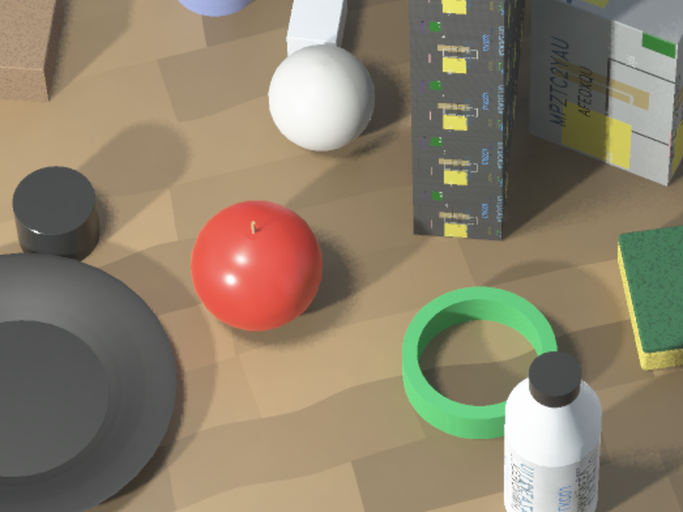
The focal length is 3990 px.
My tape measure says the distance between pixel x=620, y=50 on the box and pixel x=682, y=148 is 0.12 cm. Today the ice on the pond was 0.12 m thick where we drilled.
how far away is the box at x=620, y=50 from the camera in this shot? 2.41 m
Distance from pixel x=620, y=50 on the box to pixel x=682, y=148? I think there's been a mix-up: it looks like 0.12 m, not 0.12 cm.
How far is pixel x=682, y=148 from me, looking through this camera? 2.5 m
